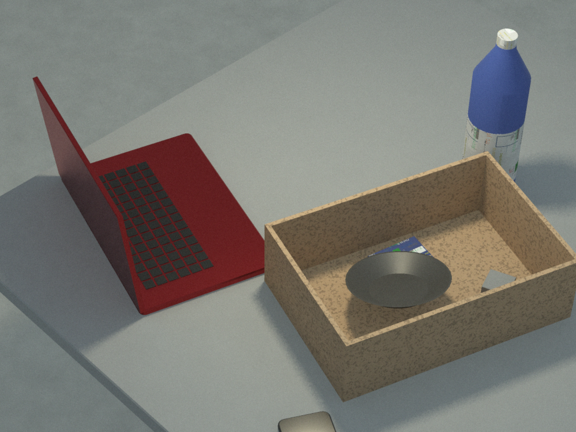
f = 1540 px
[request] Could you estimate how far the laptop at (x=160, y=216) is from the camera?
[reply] 2.42 metres.
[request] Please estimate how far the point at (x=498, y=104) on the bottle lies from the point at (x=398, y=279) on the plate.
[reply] 0.3 metres.
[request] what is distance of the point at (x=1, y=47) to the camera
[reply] 3.82 metres.
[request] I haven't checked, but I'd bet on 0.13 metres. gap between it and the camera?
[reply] 3.82 metres.
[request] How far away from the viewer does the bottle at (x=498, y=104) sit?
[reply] 2.31 metres.
